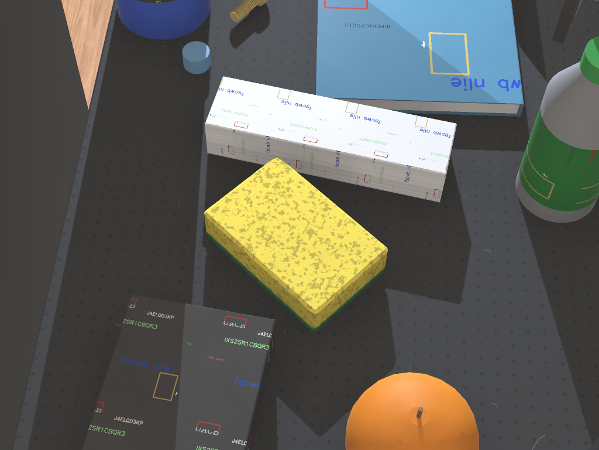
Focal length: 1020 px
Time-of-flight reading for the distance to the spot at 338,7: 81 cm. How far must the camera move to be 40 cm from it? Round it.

41 cm

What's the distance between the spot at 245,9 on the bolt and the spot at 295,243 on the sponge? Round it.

roughly 24 cm

